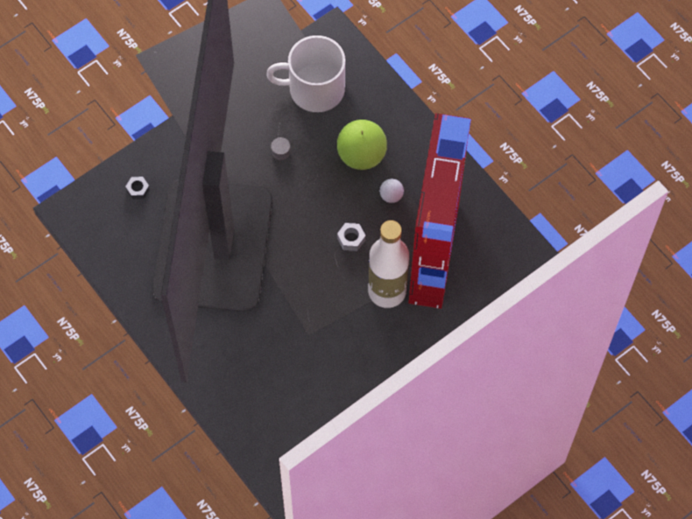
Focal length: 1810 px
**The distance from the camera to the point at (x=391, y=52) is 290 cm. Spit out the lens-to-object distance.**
290 cm.

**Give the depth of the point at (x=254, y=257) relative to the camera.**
211 cm.

